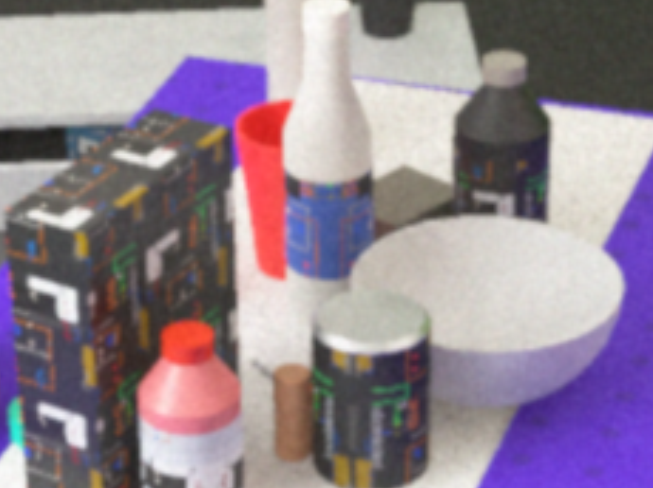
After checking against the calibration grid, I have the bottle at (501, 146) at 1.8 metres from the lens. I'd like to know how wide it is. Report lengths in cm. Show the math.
Depth = 180.0 cm (given)
Endpoints: (452, 135), (548, 138)
Size in pixels = √((548 - 452)² + (138 - 135)²) = 96 px
Focal length ≈ 2580 px
Actual size = depth × size in pixels / focal length = 180.0 × 96 / 2580 = 6.7 cm
